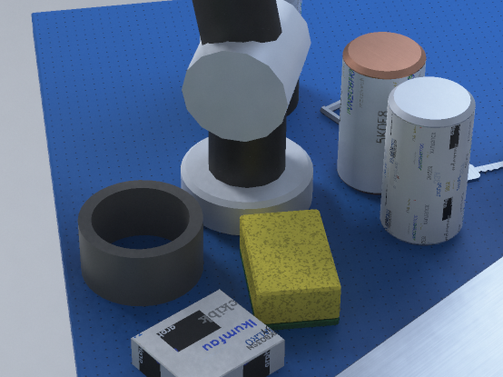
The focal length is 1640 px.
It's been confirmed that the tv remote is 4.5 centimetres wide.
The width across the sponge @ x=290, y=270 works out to 6.8 centimetres.
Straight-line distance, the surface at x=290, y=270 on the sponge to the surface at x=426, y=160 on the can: 13.5 centimetres.
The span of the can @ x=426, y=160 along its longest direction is 13.3 centimetres.
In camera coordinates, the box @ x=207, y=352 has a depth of 117 centimetres.
